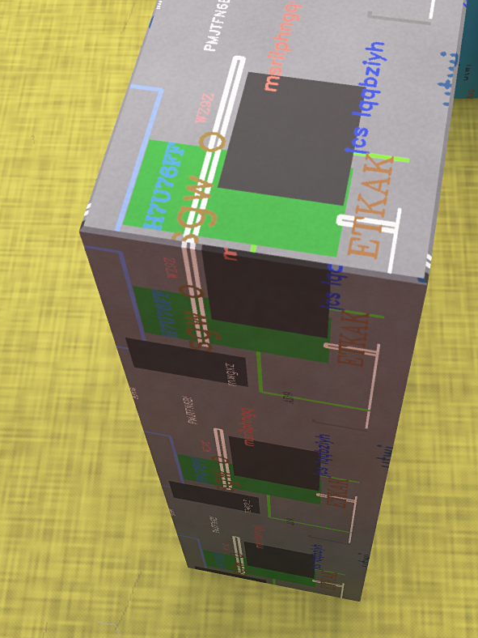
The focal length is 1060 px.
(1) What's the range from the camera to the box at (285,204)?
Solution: 19.2 centimeters
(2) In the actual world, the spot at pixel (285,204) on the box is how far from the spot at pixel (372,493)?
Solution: 11.4 centimeters
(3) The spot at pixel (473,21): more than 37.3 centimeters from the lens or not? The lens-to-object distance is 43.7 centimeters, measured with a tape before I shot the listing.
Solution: yes
